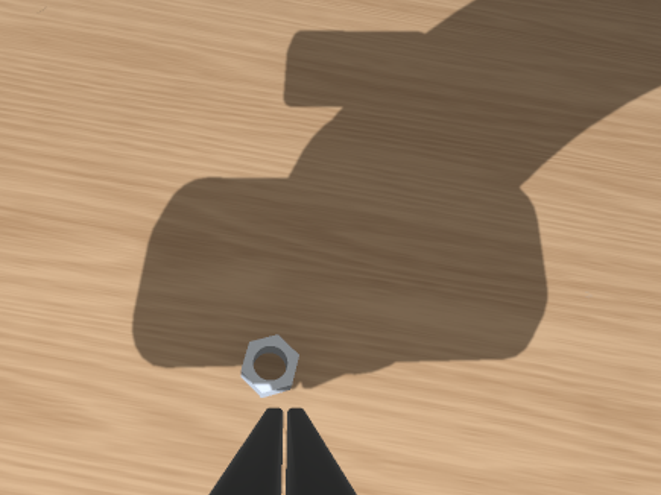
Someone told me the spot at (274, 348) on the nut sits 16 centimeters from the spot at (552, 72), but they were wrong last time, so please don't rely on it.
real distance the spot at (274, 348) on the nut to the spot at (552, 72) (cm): 18.3
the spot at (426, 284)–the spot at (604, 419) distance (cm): 7
